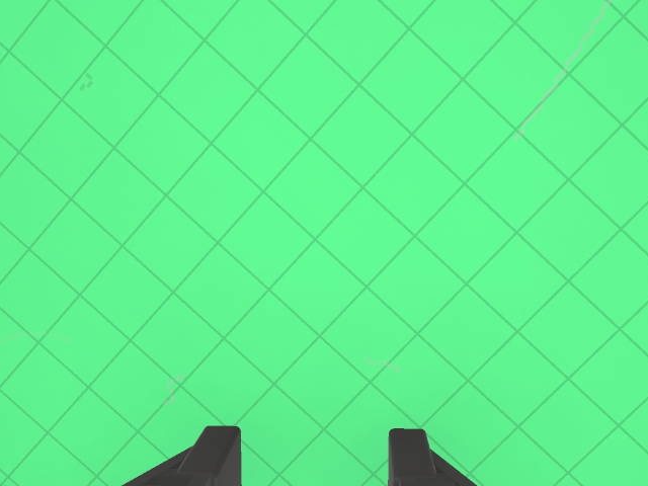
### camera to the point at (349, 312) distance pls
The point at (349, 312) sits 128 millimeters from the camera.

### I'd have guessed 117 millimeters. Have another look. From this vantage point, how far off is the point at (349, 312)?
Measured from the camera, the point at (349, 312) is 128 millimeters away.

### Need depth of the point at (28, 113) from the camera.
The distance from the camera to the point at (28, 113) is 130 millimeters.

